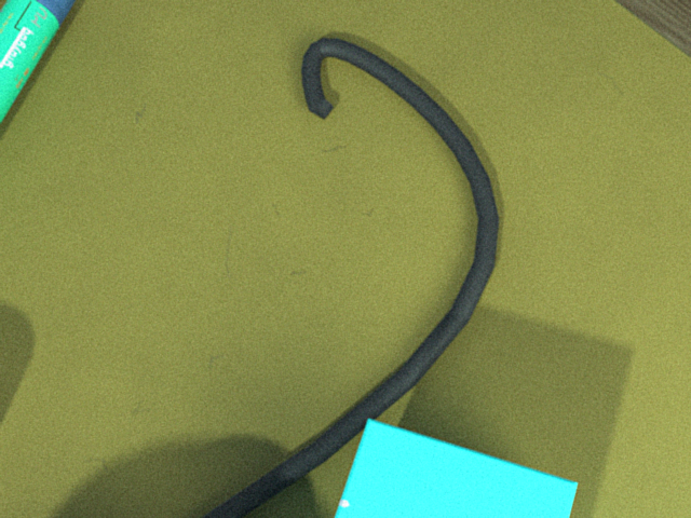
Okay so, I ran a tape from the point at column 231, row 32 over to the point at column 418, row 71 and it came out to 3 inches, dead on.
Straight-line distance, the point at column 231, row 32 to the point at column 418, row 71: 3 inches.
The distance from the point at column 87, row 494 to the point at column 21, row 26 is 7 inches.
